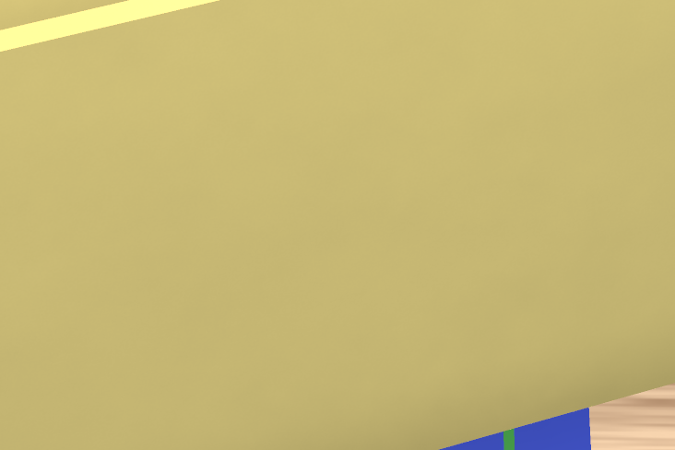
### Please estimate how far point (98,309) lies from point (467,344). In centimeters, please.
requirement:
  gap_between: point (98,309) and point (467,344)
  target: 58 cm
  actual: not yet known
Estimated: 14.5 cm.

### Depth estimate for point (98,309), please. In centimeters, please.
Close to 90.9 cm.

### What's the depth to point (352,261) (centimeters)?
Estimated at 93.7 cm.

